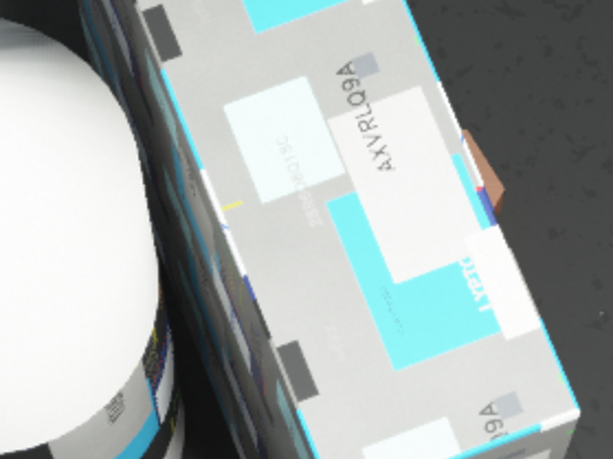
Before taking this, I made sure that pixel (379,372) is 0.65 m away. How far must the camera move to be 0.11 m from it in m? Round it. 0.54 m
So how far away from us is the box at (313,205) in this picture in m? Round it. 0.66 m
